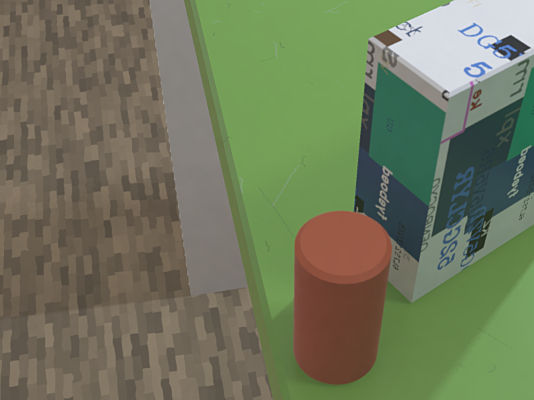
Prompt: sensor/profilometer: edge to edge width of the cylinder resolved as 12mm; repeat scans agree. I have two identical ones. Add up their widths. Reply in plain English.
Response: That comes to 24mm.

